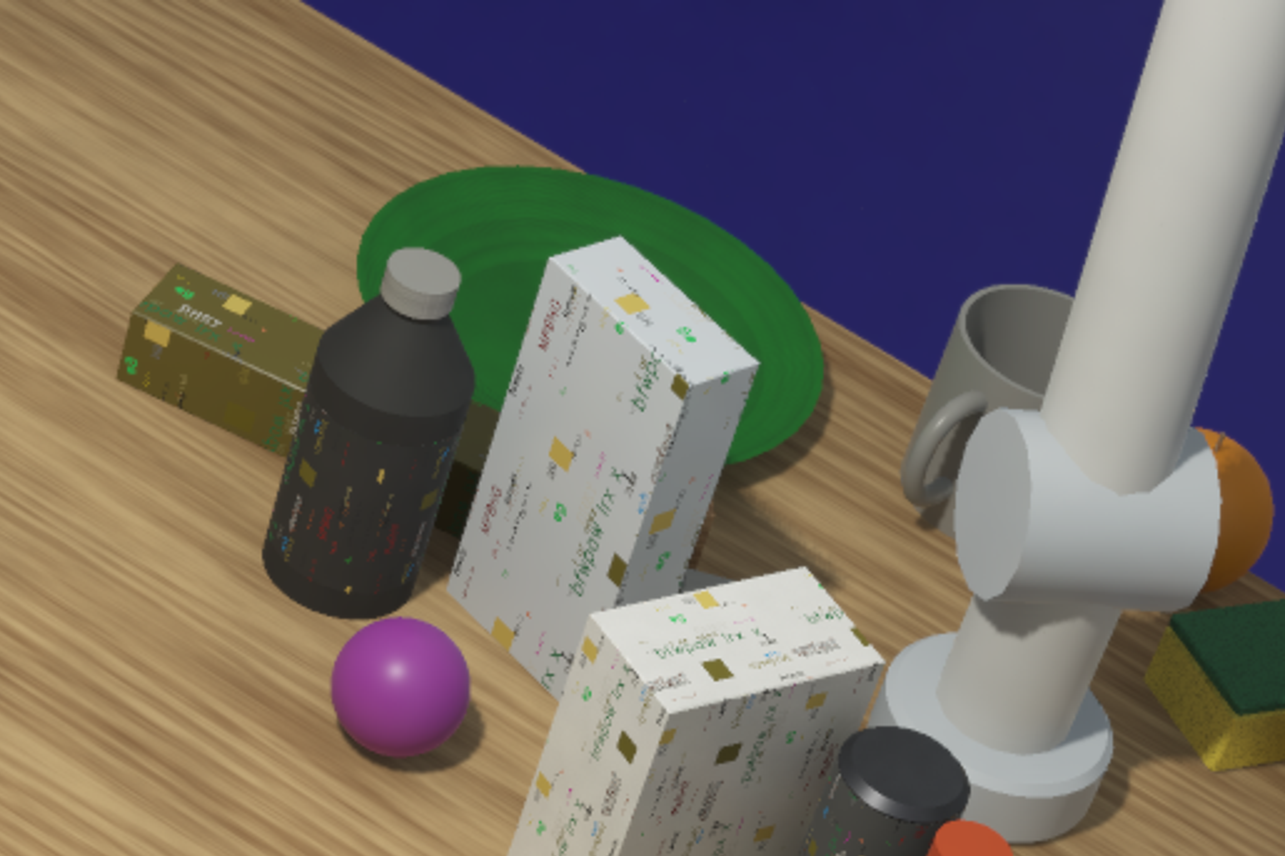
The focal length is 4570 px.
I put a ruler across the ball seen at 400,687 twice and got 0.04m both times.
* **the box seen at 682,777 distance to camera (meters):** 1.26
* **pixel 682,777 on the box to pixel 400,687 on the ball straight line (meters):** 0.11
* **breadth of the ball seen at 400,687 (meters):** 0.04
